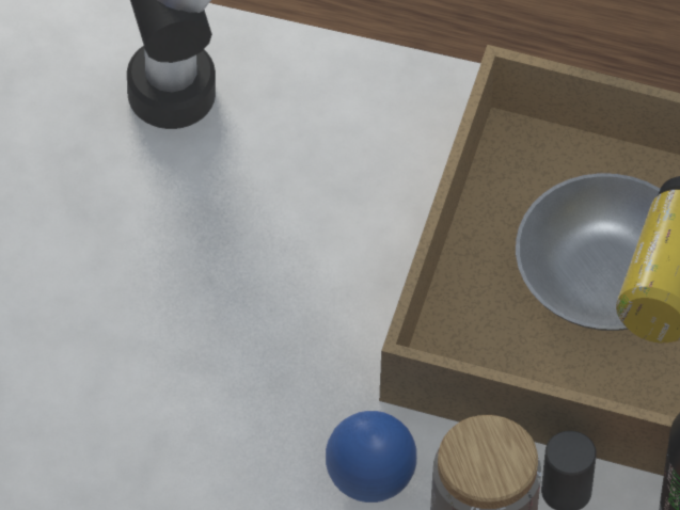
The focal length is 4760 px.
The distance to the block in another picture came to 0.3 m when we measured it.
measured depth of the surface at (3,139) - 3.8 m
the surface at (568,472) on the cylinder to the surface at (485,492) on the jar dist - 0.1 m
